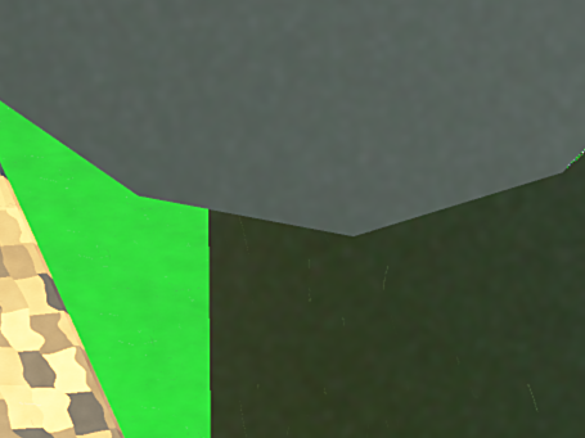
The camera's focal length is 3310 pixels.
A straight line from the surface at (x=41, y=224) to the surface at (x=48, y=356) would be 239cm long.
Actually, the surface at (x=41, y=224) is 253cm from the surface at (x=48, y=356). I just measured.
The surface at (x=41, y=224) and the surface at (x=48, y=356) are 253cm apart.
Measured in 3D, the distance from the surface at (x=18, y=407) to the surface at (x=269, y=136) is 75cm.
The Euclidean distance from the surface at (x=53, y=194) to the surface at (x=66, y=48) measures 338cm.
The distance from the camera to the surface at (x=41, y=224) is 364cm.
